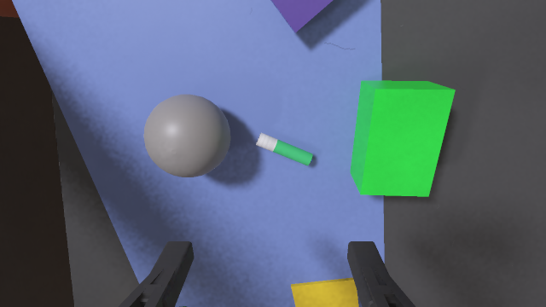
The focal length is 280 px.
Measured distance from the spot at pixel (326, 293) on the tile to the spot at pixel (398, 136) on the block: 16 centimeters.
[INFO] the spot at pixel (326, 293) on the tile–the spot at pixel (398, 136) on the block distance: 16 centimeters.
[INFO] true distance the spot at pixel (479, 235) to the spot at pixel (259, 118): 19 centimeters.
